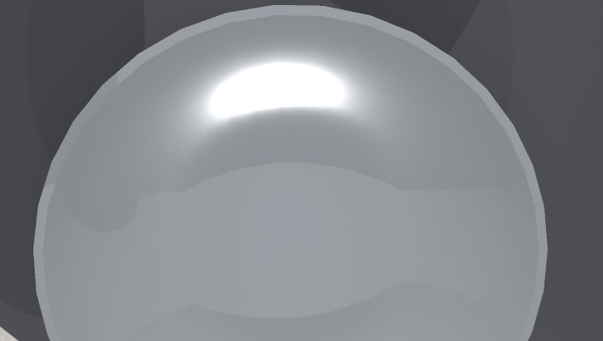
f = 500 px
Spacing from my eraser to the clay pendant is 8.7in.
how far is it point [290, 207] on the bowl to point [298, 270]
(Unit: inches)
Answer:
1in
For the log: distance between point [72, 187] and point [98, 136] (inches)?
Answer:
0.7in
